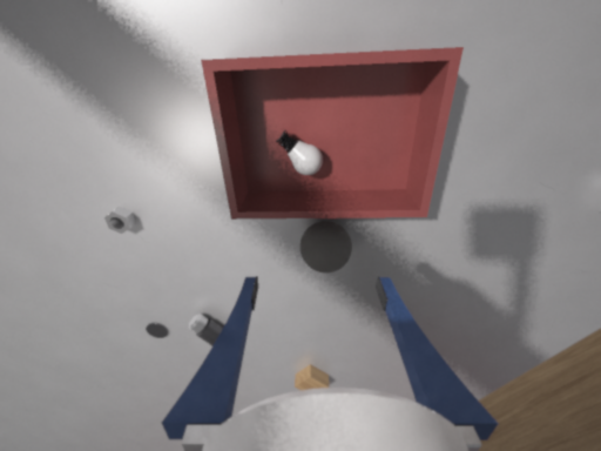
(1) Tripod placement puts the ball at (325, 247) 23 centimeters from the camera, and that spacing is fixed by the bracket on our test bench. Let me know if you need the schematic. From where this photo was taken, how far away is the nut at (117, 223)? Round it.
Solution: 27 centimeters.
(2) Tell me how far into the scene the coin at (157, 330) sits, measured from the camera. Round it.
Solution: 36 centimeters.
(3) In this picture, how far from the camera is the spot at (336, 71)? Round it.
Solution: 20 centimeters.
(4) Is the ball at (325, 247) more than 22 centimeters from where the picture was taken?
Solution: Yes.
